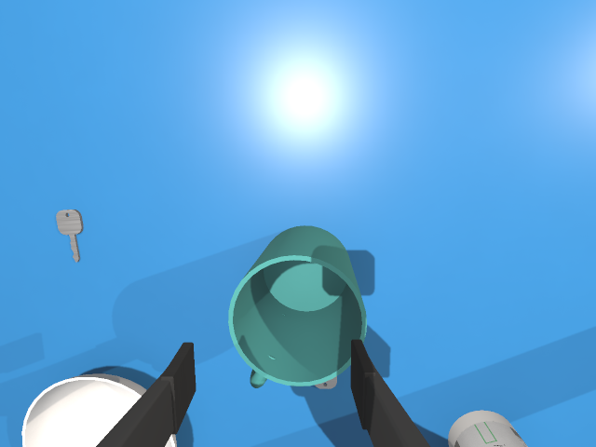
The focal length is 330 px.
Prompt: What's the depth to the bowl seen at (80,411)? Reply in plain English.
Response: It's roughly 35.7 cm from the lens.

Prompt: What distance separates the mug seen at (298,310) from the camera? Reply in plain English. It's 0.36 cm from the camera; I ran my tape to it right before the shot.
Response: Roughly 32.3 cm. The 0.36 cm figure must have the wrong number or unit.

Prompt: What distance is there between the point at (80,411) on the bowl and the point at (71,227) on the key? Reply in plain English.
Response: approx 20.3 cm

